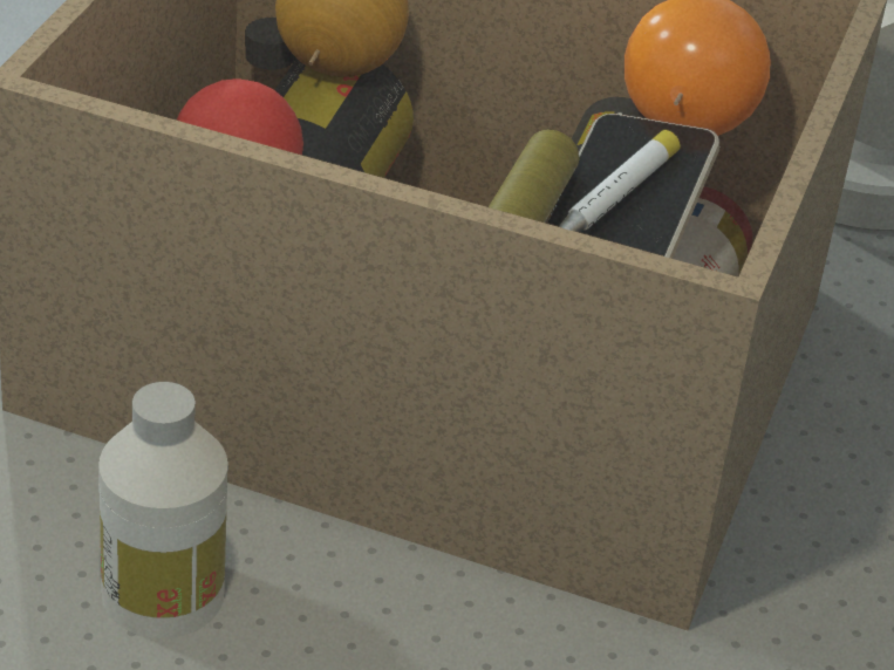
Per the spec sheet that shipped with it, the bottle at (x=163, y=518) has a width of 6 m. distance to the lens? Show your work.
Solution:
6 m can't be right, so I'll go by the picture.
Real size: about 6.1 cm
Opposite edges: (100, 510), (225, 510)
Size in pixels = 225 - 100 = 125 px
Focal length: about 2260 px
Distance from the camera = focal length * real size / size in pixels = 2260 * 6.1 / 125 = 110.3 cm
